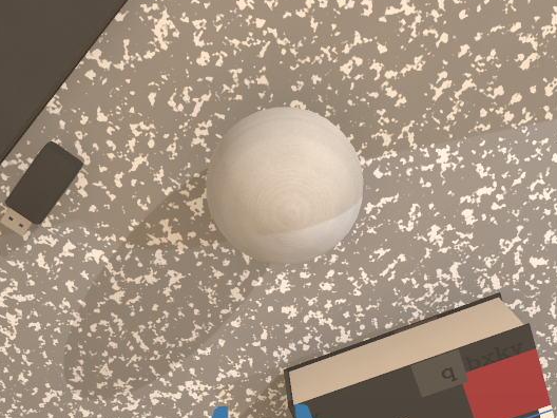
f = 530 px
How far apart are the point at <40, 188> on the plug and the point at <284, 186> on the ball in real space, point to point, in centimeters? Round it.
12
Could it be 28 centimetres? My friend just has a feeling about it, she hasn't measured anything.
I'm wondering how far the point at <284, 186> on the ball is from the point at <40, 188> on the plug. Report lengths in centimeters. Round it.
12
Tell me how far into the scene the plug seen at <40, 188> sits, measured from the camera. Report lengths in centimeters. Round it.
24
